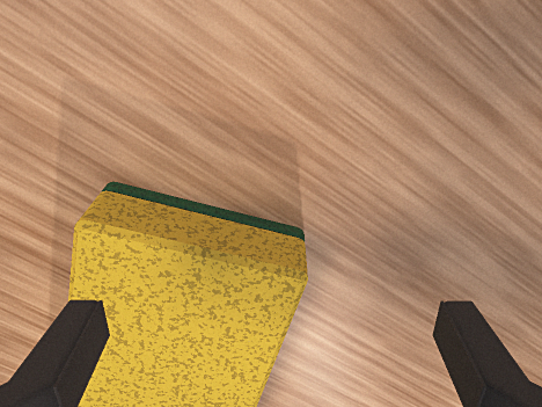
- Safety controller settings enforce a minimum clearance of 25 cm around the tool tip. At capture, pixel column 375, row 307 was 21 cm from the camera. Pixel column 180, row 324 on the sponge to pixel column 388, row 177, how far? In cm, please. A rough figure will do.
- roughly 10 cm
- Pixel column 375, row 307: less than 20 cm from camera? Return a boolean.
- false
